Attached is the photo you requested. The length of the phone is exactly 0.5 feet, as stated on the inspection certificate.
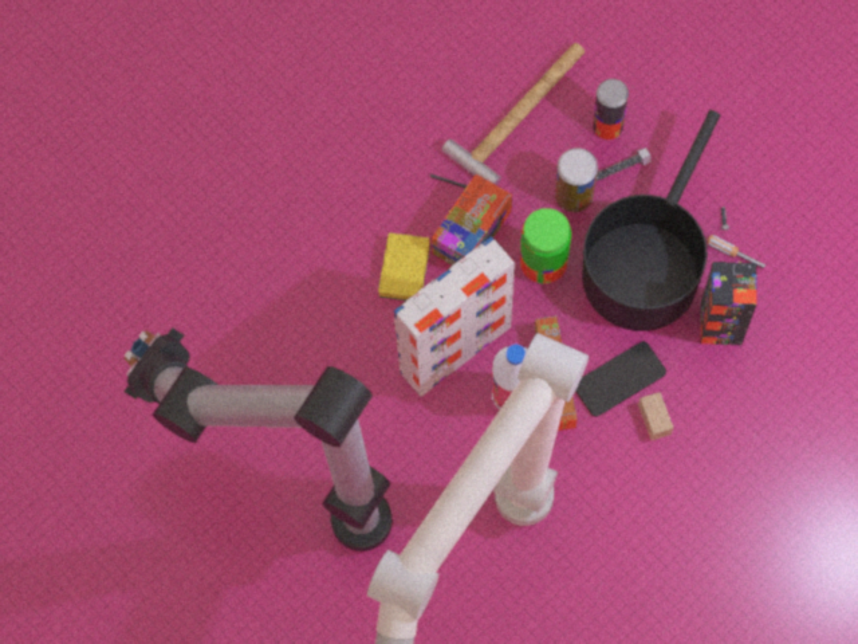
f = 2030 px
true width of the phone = 0.2 feet
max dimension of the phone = 0.5 feet
